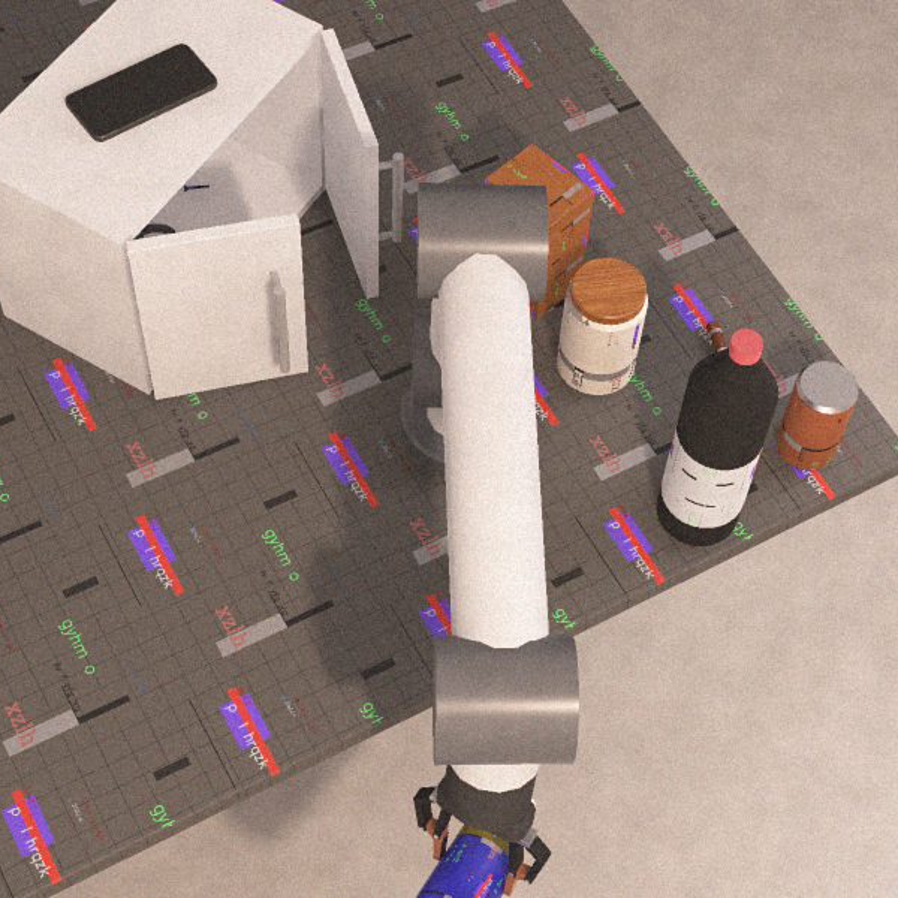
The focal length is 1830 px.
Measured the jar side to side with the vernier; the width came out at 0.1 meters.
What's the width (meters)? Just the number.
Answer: 0.1
